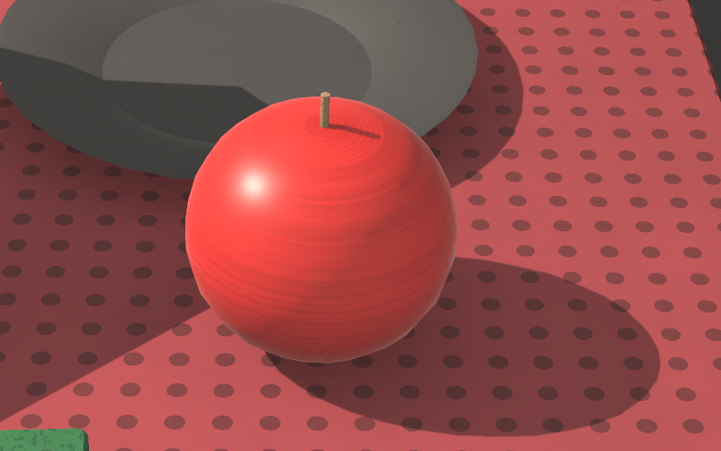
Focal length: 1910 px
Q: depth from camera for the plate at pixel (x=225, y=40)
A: Somewhere near 68.4 cm.
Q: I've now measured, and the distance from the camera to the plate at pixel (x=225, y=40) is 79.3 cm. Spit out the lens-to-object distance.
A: The depth is 79.3 cm.
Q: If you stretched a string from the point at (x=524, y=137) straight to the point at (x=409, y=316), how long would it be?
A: Straight line: 16.1 cm.
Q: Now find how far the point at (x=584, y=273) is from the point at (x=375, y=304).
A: It comes to 11.5 cm.
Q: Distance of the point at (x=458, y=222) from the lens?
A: That's 70.6 cm.
